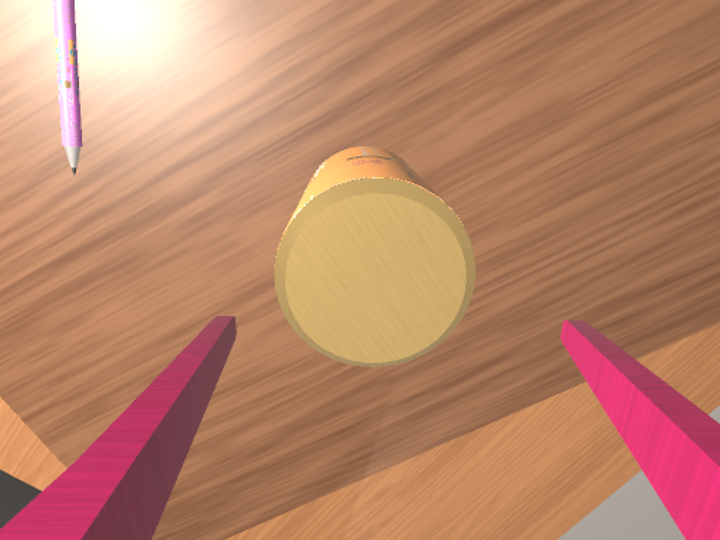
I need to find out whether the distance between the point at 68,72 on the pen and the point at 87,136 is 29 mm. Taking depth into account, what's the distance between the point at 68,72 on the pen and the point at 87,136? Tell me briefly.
It's about 32 mm.
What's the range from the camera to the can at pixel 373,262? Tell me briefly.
Around 149 mm.
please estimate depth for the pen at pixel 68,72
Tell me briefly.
Roughly 232 mm.
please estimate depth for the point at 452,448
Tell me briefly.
Looks like 325 mm.
